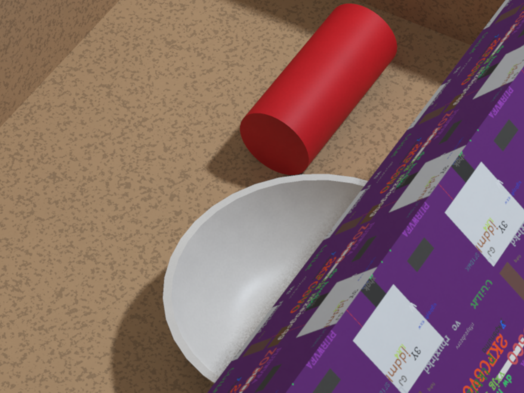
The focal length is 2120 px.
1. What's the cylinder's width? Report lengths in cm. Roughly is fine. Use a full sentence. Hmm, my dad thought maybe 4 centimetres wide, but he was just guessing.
The width across the cylinder works out to 3 centimetres.
